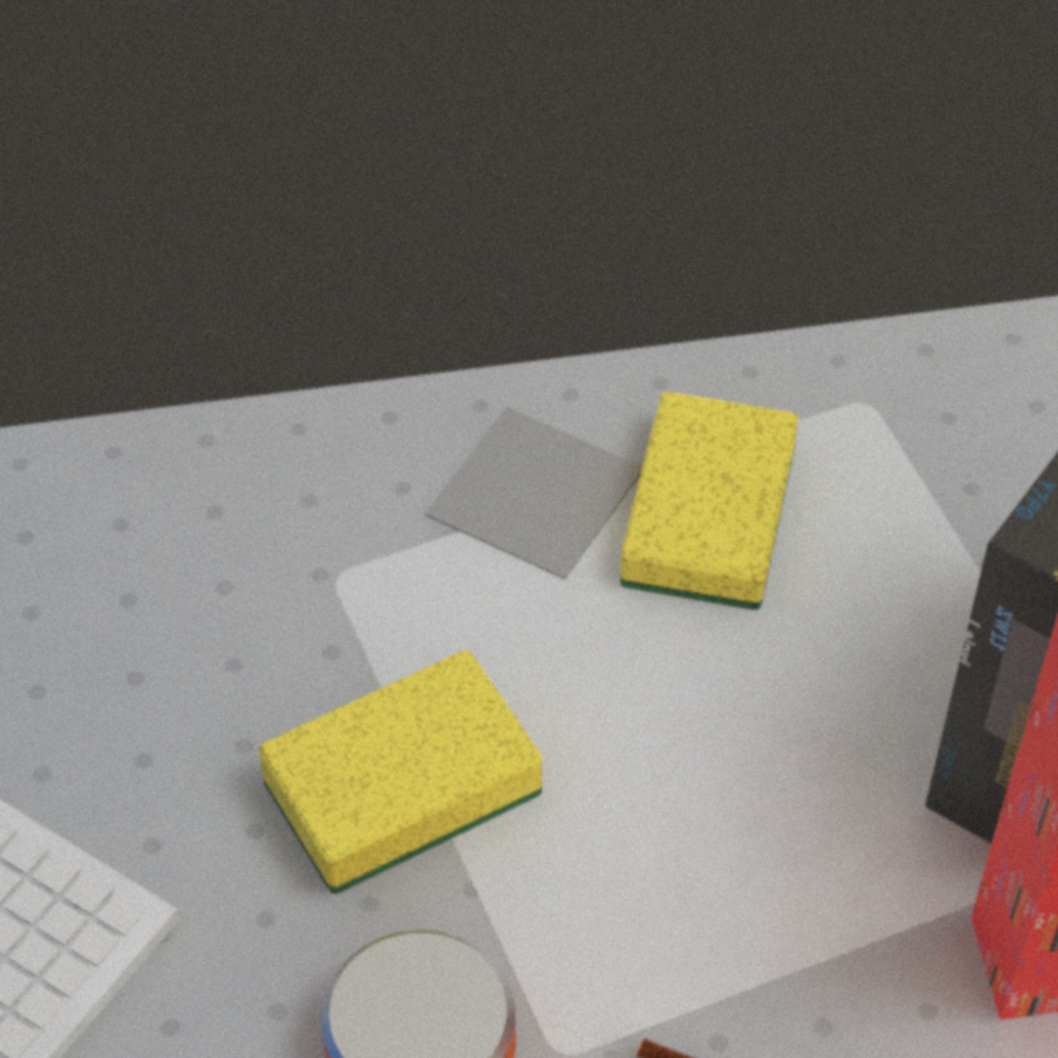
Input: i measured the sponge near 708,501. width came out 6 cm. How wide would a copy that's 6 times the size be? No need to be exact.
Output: 36 cm
